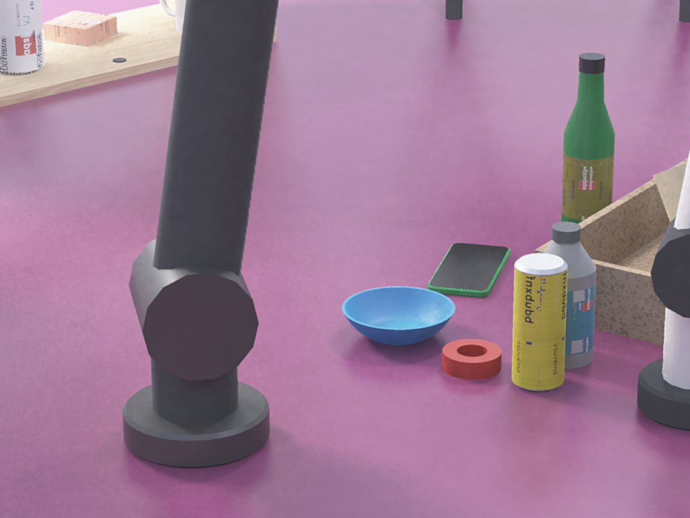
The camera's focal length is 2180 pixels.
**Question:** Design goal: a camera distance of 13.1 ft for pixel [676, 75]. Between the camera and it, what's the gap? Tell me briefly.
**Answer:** Estimated at 10.7 ft.

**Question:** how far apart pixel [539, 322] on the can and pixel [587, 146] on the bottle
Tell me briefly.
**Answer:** It's about 1.4 ft.

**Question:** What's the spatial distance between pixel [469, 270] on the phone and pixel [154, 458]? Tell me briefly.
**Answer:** Around 1.9 ft.

